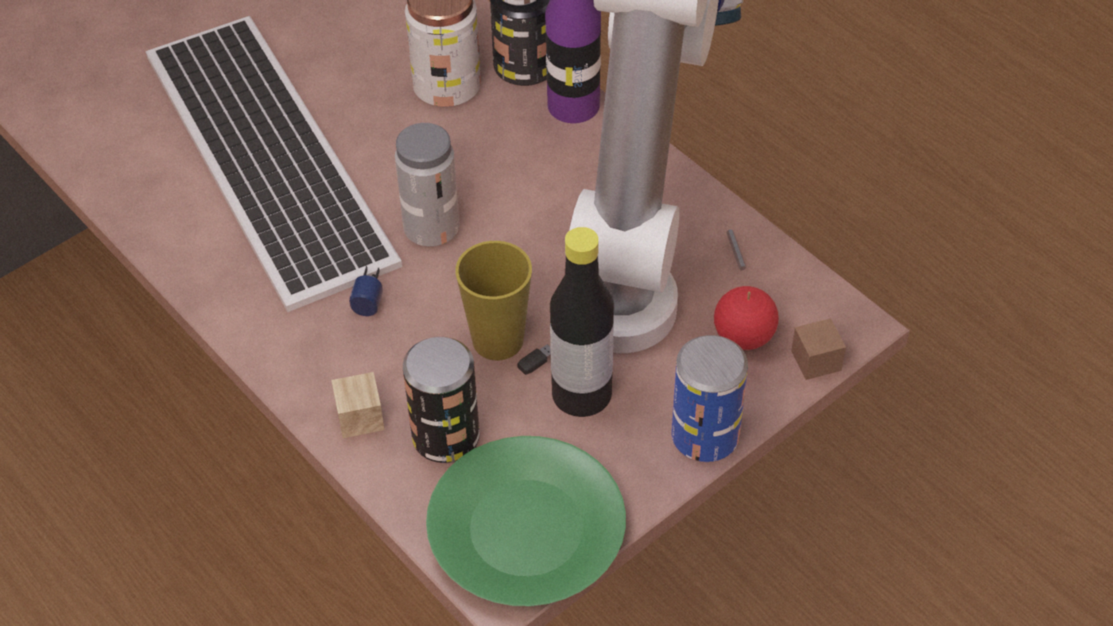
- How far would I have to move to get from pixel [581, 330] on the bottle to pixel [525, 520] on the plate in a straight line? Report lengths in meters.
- roughly 0.19 metres
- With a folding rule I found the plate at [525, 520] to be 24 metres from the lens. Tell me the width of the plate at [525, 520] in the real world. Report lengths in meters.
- roughly 0.18 metres
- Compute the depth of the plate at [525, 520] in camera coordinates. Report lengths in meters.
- 24 metres can't be right. It looks like about 1.64 metres.
